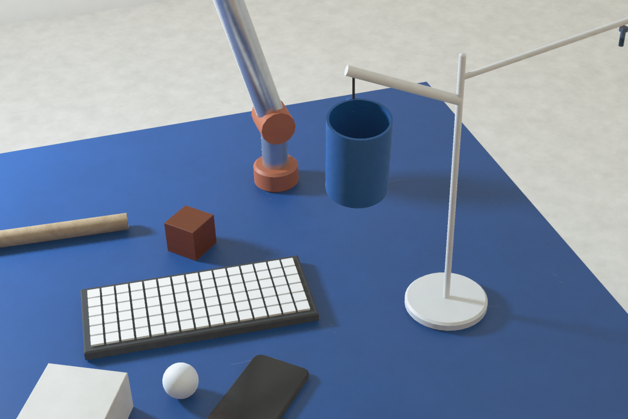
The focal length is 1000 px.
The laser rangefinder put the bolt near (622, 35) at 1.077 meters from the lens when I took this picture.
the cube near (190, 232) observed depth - 1.33 meters
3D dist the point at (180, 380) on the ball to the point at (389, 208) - 0.461 meters
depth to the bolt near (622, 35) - 1.077 meters
